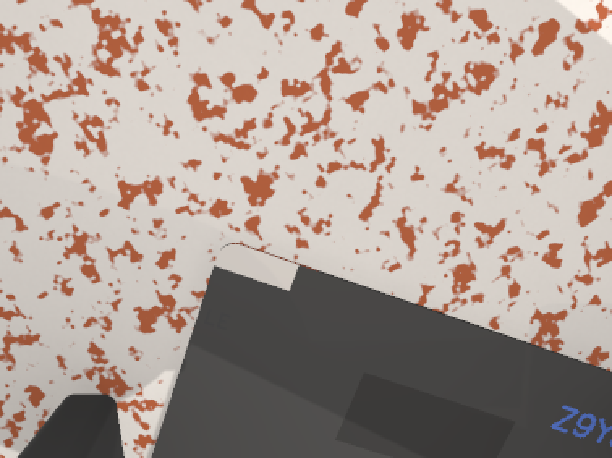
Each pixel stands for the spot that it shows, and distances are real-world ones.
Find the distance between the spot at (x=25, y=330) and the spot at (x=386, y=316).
64 millimeters

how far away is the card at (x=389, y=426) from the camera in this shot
123 millimeters

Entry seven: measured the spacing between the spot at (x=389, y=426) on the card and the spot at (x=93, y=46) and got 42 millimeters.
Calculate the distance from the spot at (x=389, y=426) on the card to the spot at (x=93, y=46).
42 millimeters

